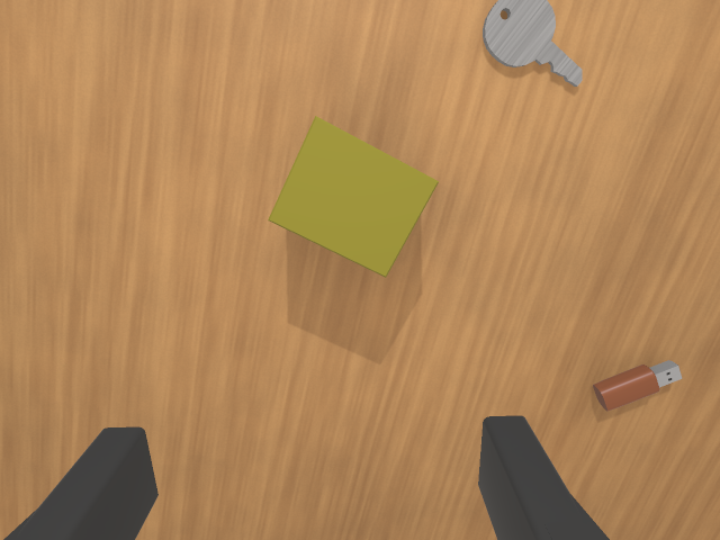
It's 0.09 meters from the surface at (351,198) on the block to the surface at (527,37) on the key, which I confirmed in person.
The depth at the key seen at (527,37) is 0.16 meters.
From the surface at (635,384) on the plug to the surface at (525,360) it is 0.05 meters.
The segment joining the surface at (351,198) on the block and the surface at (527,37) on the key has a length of 0.09 meters.
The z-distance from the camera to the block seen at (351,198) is 0.14 meters.
